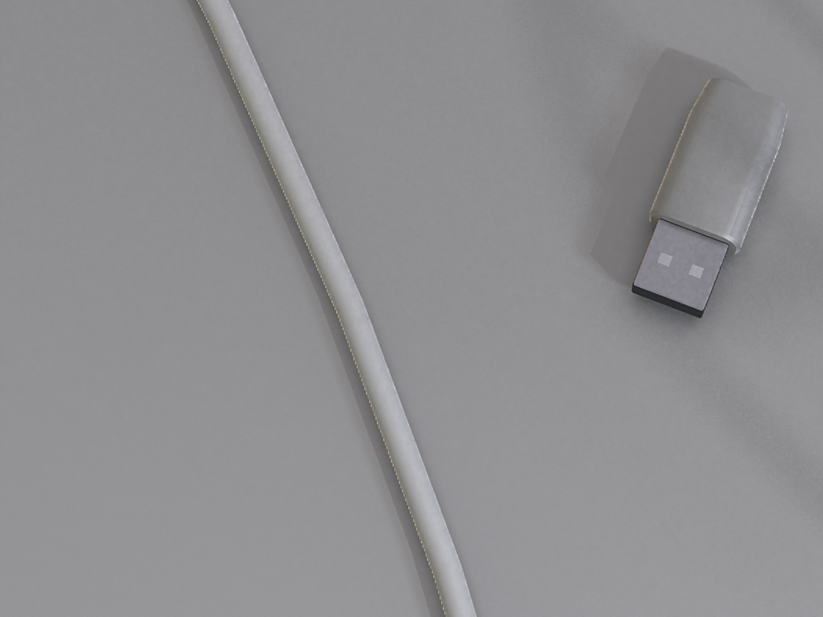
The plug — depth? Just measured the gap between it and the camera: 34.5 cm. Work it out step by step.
Depth ≈ 34.5 cm (your figure)
So the depth is 34.5 cm.
